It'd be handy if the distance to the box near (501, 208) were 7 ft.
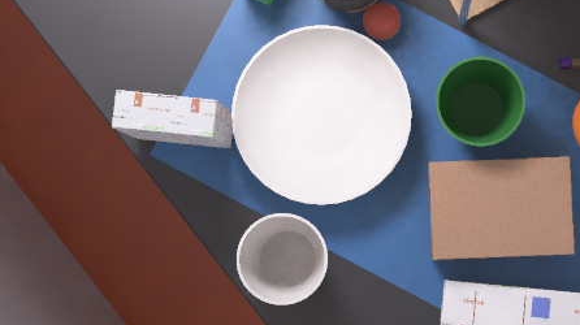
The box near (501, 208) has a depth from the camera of 6 ft.
